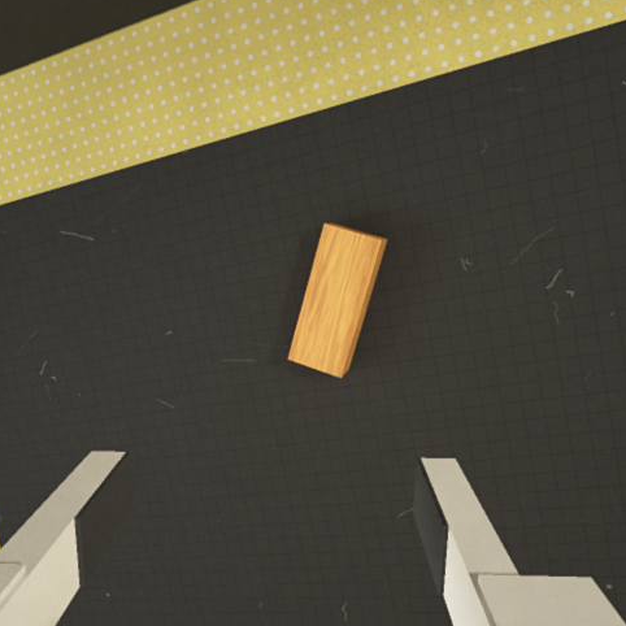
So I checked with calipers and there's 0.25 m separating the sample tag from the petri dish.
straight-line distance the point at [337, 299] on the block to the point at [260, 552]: 0.209 m
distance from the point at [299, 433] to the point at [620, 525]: 0.211 m
